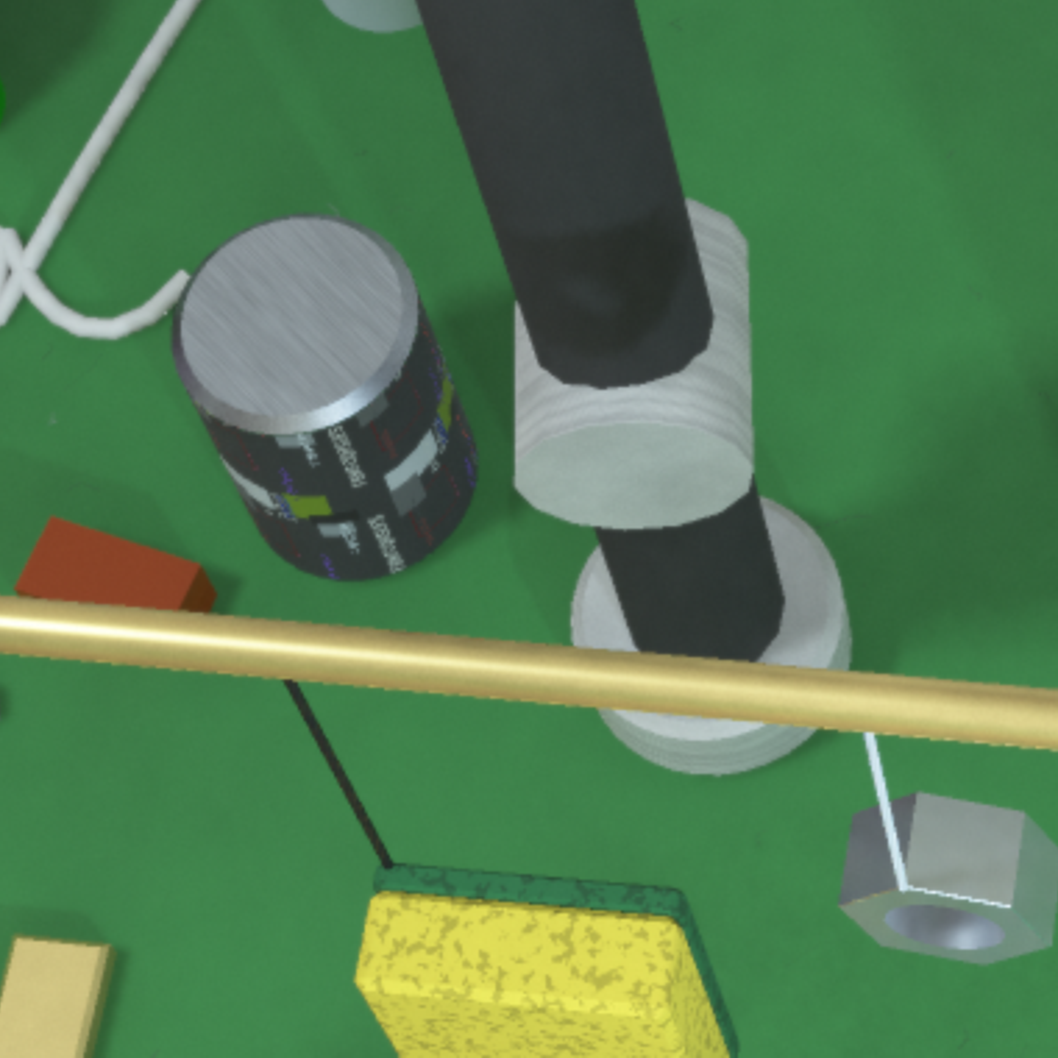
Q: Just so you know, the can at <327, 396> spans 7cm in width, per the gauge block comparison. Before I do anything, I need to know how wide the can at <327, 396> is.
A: 7cm
